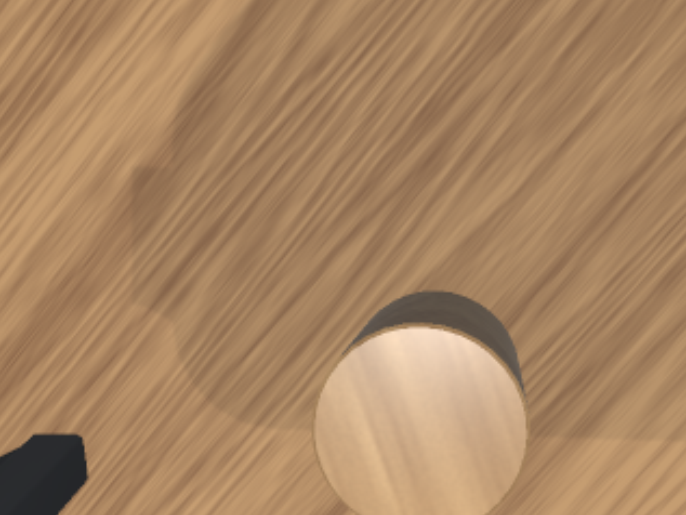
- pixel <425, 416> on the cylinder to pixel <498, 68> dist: 6.1 centimetres.
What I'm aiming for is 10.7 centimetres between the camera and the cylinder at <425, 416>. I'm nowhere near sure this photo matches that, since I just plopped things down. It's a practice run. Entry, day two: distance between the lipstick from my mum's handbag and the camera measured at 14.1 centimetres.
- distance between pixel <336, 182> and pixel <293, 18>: 2.8 centimetres.
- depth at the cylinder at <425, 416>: 10.6 centimetres.
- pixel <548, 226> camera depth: 13.3 centimetres.
